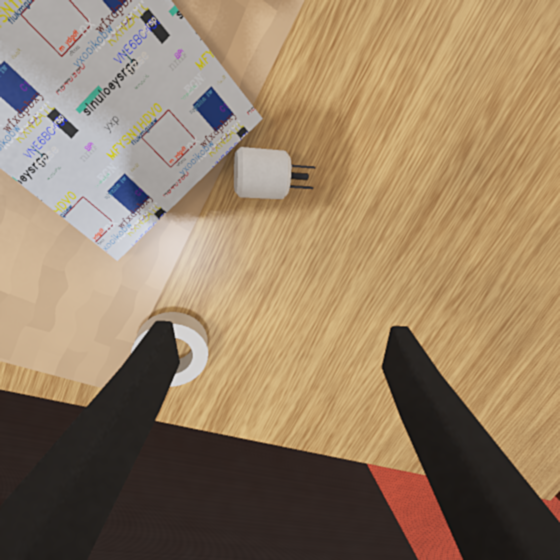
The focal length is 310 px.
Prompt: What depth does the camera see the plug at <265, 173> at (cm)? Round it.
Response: 19

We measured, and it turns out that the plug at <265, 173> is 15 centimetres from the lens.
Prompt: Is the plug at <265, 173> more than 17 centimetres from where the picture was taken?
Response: no

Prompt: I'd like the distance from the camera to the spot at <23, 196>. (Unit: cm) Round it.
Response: 15

